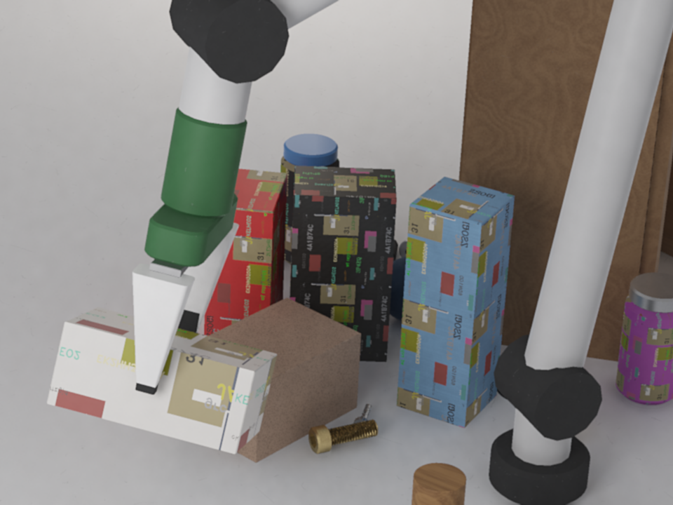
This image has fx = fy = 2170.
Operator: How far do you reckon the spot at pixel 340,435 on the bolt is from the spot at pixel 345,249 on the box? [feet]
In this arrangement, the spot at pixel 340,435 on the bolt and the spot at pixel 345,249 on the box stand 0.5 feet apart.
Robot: 0.5 feet
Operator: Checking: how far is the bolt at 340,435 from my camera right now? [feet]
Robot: approximately 5.1 feet
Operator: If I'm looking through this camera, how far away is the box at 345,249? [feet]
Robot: approximately 5.4 feet
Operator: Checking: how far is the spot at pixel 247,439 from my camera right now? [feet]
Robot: approximately 4.5 feet
